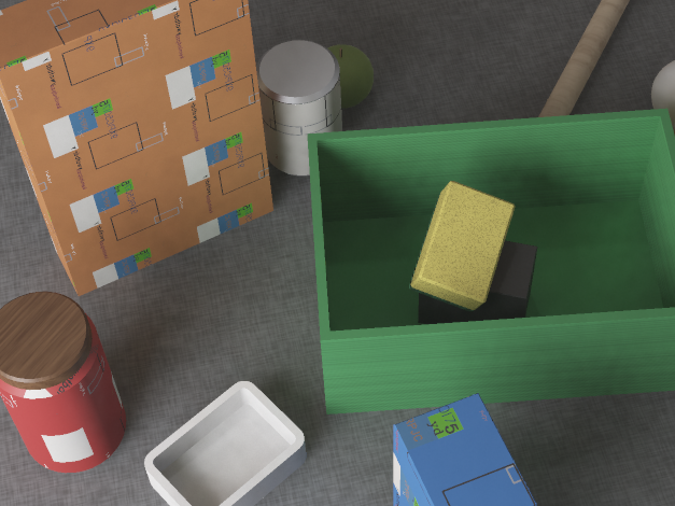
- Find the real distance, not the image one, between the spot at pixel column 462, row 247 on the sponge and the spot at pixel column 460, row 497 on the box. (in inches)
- approx. 9.3 in
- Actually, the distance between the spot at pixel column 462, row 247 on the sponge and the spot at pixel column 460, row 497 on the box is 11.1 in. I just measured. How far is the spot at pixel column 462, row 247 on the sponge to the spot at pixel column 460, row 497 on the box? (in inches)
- 11.1 in
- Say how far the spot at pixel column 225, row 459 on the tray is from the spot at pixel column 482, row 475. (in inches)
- approx. 12.1 in
